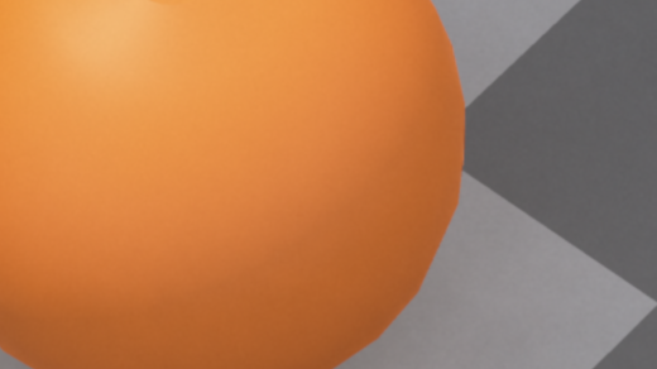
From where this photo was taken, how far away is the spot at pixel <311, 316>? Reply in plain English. Looks like 70 cm.
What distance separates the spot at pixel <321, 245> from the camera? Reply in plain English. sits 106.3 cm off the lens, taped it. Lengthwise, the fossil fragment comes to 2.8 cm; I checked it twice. The camera is 106.3 cm from the spot at pixel <321, 245>.
